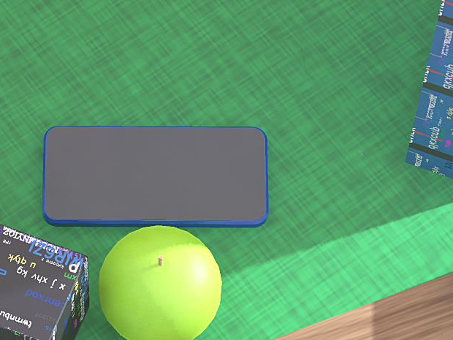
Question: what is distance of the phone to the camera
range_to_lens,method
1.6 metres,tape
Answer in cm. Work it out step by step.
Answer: Distance = 160.0 cm (given)
No estimate is needed, so the answer is 160.0 cm.
